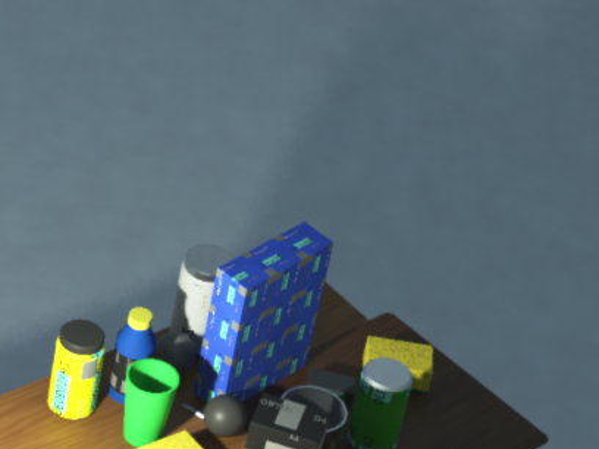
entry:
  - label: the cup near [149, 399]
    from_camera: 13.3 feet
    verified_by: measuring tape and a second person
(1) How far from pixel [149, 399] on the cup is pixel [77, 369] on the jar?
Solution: It comes to 0.4 feet.
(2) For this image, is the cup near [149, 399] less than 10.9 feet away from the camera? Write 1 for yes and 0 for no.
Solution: 0
